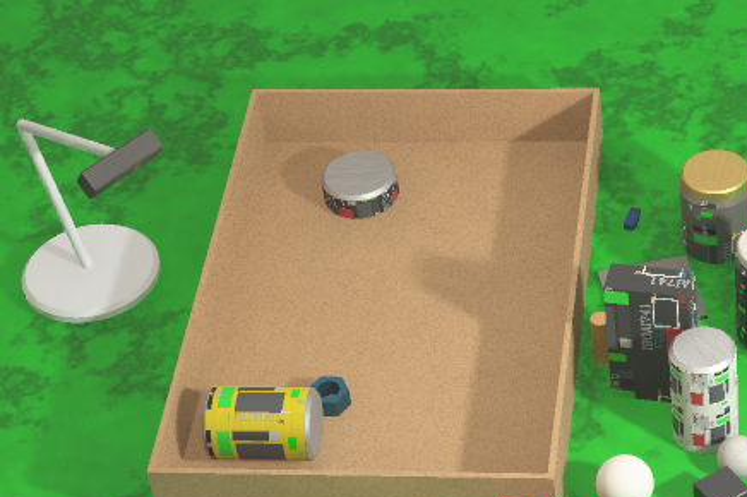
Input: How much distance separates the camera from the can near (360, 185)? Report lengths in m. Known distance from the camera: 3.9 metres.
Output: 3.9
